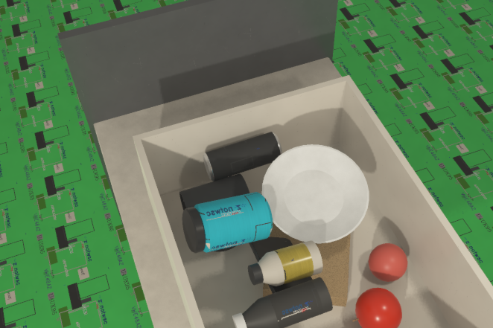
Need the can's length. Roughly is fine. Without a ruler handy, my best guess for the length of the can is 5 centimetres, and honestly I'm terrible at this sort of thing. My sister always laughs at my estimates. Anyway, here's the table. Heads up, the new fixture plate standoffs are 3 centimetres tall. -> 14 centimetres
